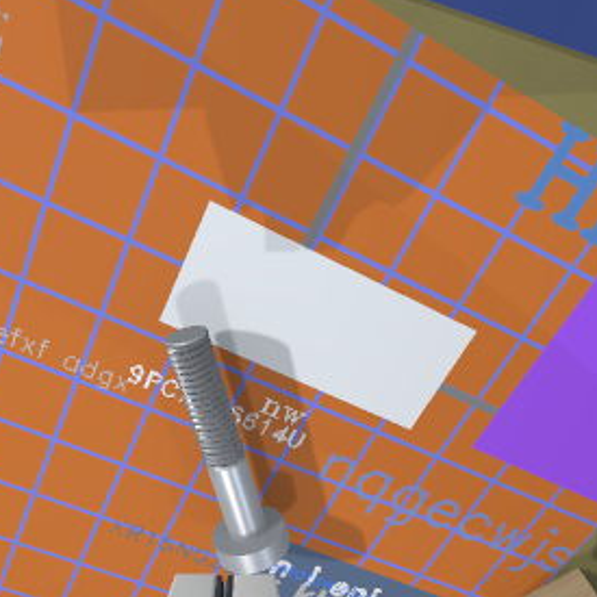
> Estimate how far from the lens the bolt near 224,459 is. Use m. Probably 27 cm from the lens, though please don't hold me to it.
0.211 metres
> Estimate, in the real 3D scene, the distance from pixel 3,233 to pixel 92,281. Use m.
0.032 metres
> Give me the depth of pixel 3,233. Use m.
0.204 metres
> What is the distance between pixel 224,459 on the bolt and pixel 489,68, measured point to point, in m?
0.152 metres
